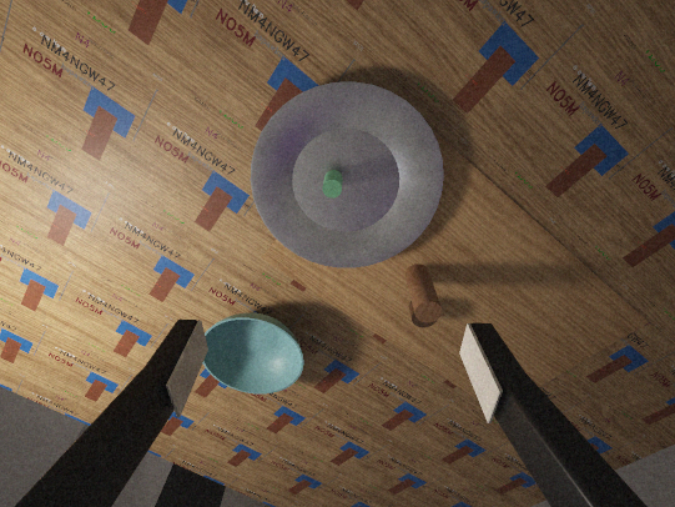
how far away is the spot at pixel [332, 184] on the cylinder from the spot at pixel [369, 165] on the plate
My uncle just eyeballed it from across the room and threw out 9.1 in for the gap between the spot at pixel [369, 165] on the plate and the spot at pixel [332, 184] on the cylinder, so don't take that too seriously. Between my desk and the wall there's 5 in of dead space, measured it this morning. ~2.2 in
